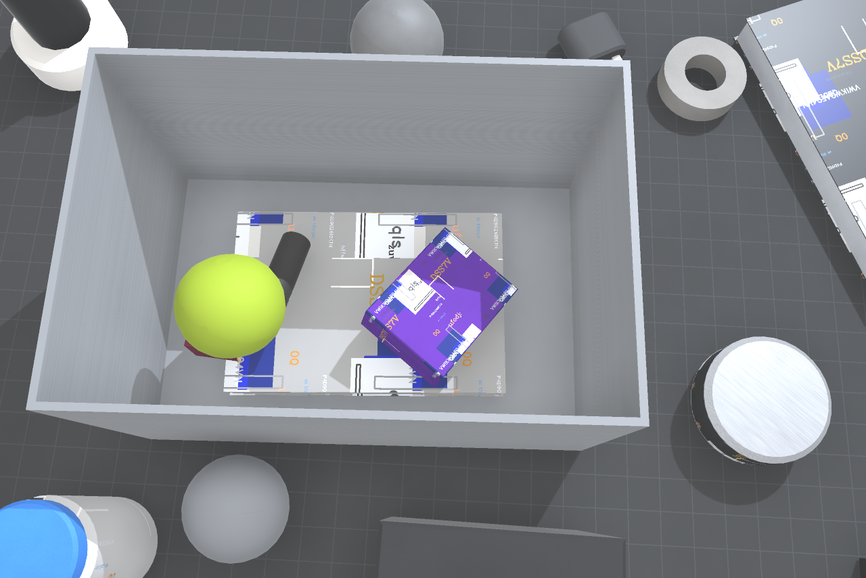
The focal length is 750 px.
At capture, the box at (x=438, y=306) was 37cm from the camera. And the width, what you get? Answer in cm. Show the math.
Distance = 37.0 cm (your figure)
Endpoints: (395, 354), (480, 257)
Size in the image = sqrt((480 - 395)^2 + (354 - 257)^2) = 129 px
Actual size = distance * size in the image / focal length = 37.0 * 129 / 750 = 6.4 cm
